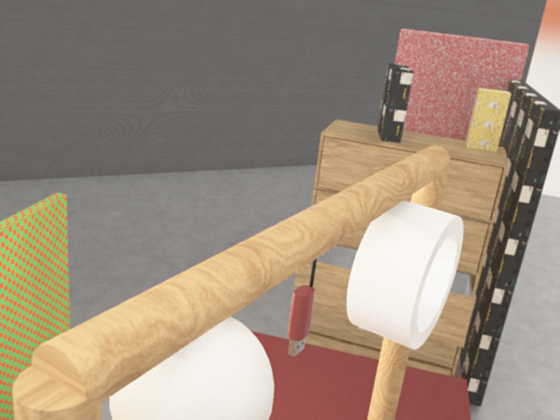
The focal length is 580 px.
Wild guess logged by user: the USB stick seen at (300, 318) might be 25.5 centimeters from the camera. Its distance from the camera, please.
approximately 34.1 centimeters
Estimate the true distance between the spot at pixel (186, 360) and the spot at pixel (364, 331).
approximately 169 centimeters
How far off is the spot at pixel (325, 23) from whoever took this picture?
approximately 397.8 centimeters
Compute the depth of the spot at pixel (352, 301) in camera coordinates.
approximately 41.2 centimeters
